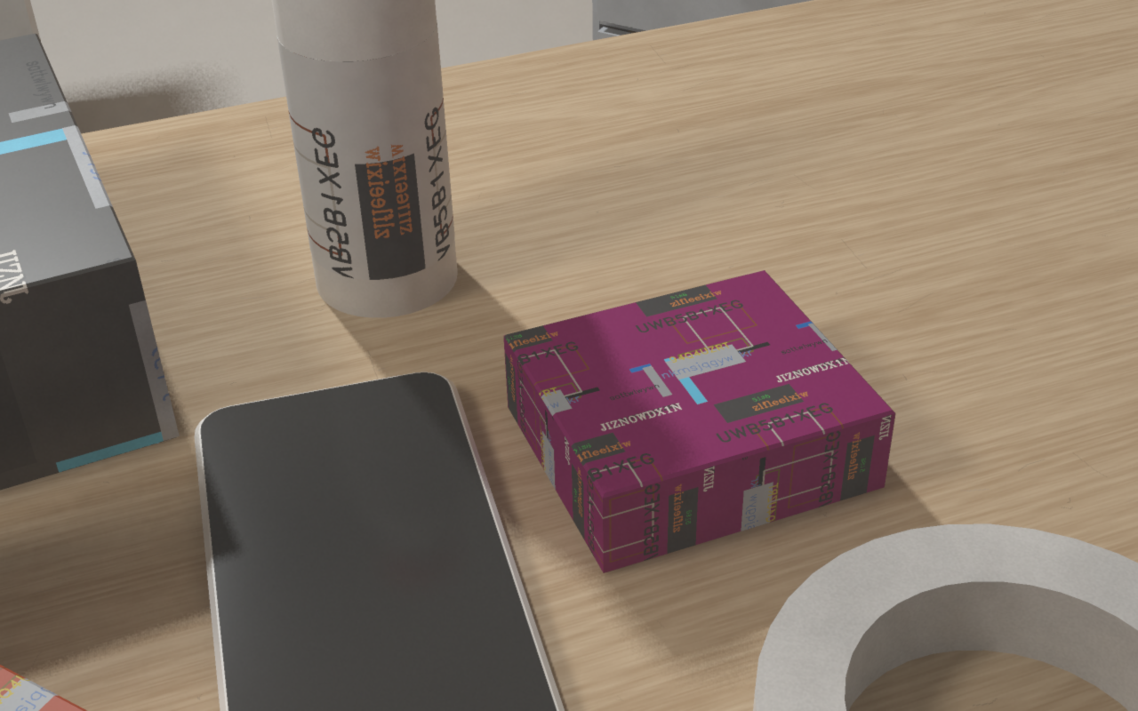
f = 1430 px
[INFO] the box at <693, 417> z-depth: 37.6 centimetres.
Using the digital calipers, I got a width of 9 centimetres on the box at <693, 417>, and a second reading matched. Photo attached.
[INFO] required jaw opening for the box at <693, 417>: 9 centimetres.
